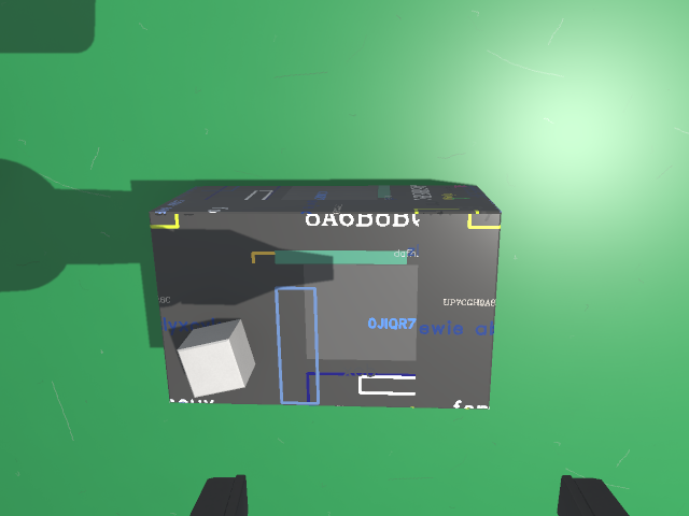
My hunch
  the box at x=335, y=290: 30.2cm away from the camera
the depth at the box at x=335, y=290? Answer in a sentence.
Along the camera's viewing axis, the box at x=335, y=290 is 25cm out.

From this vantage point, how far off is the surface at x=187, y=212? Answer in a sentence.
The z-distance from the camera to the surface at x=187, y=212 is 24.5cm.

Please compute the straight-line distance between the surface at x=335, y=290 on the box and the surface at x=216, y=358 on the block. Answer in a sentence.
As the crow flies, the surface at x=335, y=290 on the box to the surface at x=216, y=358 on the block is 5.6cm.

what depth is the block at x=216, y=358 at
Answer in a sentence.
Measured from the camera, the block at x=216, y=358 is 23.7cm away.

